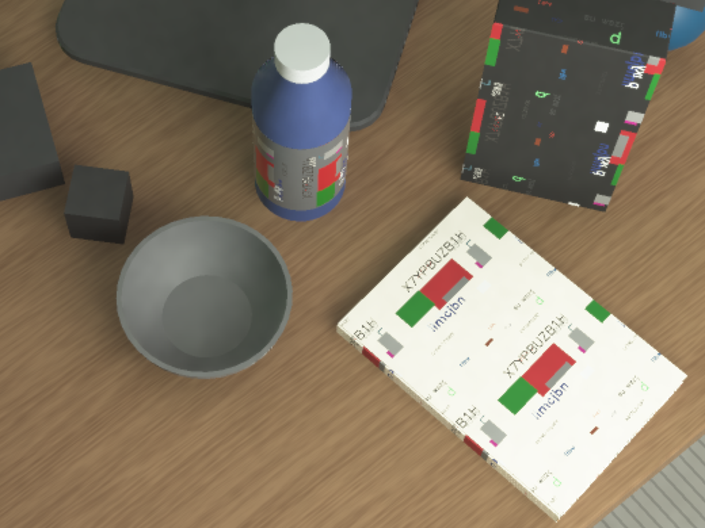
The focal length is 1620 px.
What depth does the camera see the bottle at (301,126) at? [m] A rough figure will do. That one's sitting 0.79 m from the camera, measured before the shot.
It's 0.79 m, as stated.
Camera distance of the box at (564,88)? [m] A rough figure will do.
0.79 m from the camera.
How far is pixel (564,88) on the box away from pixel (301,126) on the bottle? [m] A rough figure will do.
0.13 m
